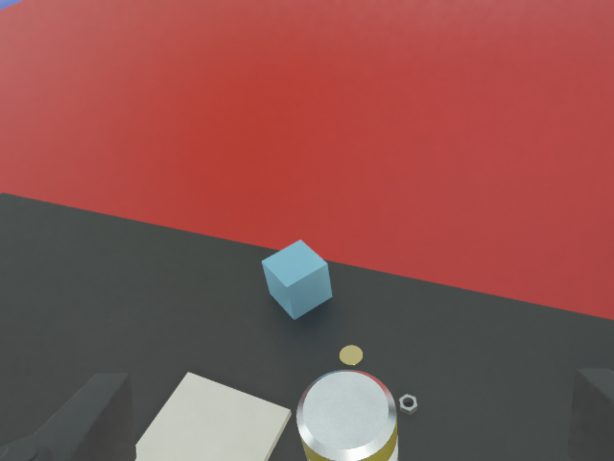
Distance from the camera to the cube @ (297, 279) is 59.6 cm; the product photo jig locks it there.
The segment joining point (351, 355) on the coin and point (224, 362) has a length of 14.7 cm.
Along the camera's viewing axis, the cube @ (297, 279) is 59.6 cm out.
